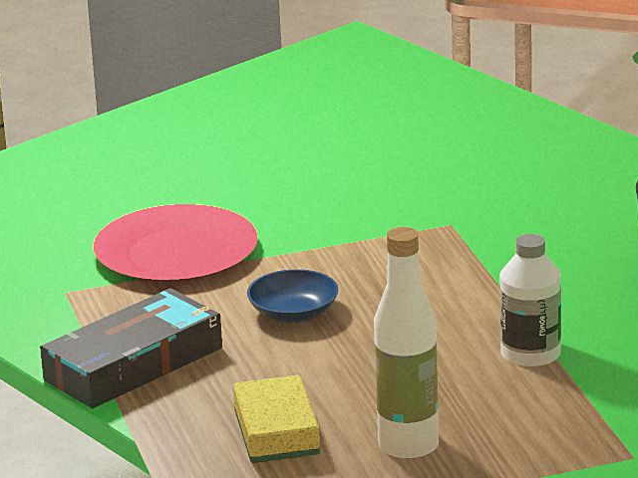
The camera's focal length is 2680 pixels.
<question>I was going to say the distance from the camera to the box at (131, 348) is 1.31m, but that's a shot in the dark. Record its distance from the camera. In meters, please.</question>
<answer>Roughly 2.75m.</answer>
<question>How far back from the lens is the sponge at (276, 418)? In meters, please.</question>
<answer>Roughly 2.63m.</answer>
